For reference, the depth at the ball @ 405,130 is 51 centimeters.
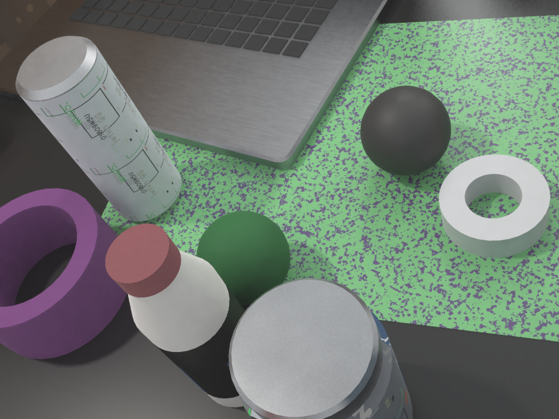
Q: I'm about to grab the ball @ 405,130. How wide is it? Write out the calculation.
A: Depth ≈ 51.0 cm (your figure)
Opposite edges: (360, 130), (450, 130)
Span in pixels = 450 - 360 = 90 px
Focal length ≈ 660 px
True span = depth · span in pixels / focal length = 51.0 · 90 / 660 = 7.0 cm
